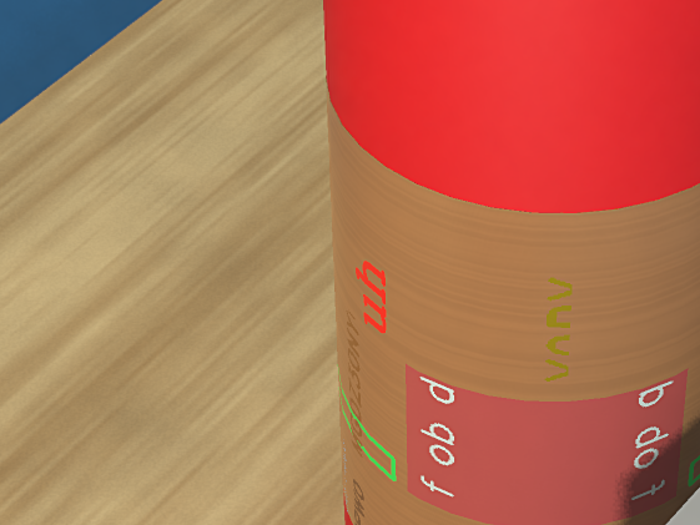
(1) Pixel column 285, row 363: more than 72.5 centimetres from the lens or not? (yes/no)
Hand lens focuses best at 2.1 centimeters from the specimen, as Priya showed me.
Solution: No
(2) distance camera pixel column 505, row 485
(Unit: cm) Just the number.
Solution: 47.2
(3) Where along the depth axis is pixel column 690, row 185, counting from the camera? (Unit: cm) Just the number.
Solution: 42.7
